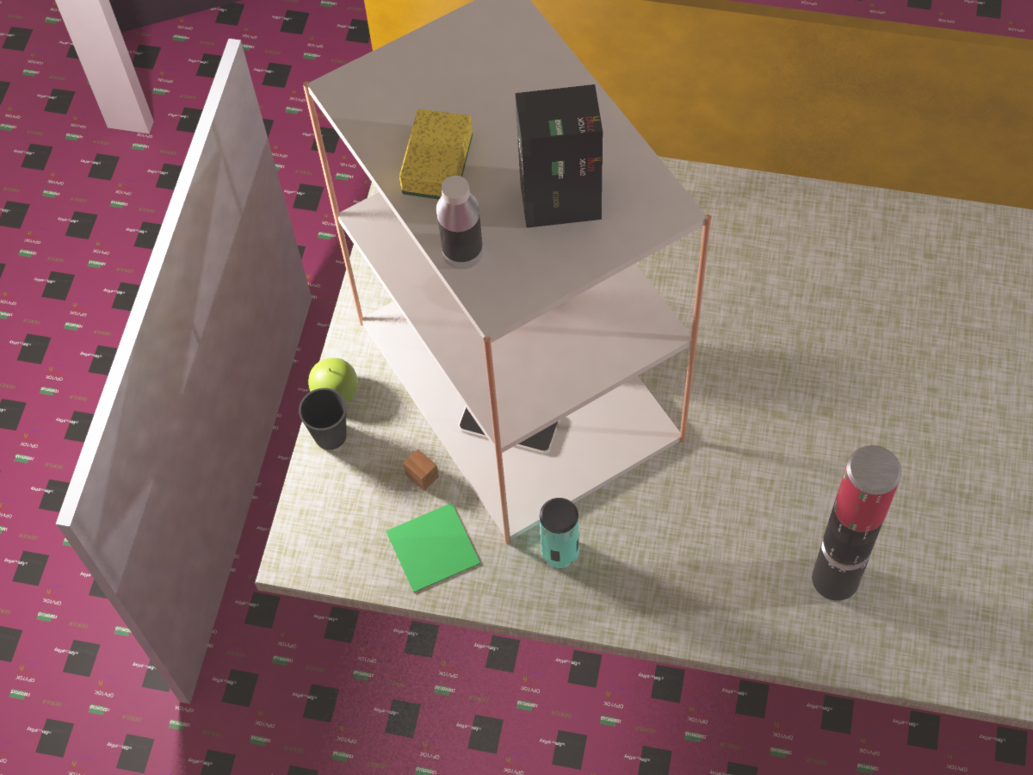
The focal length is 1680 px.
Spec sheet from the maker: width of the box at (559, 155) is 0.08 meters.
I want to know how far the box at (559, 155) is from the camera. 1.62 meters
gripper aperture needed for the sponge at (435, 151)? 0.06 meters
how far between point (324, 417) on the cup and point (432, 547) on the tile 0.23 meters
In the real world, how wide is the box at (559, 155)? 0.08 meters
